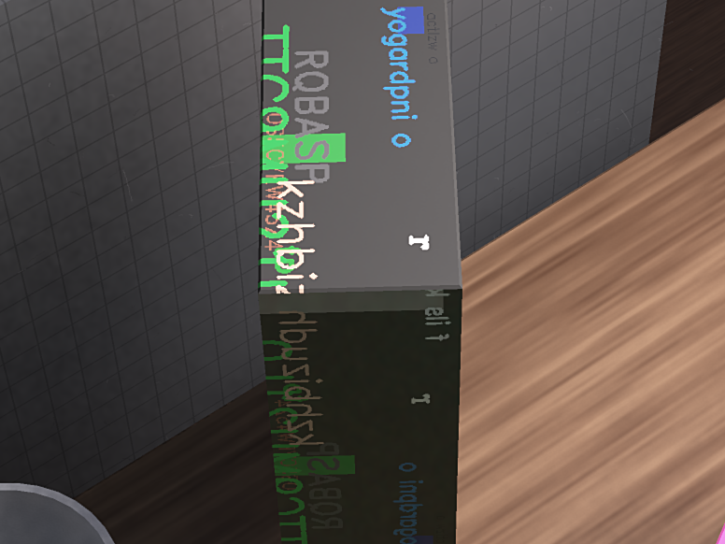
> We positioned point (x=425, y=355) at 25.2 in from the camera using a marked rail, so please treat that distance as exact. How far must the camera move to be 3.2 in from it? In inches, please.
22 in
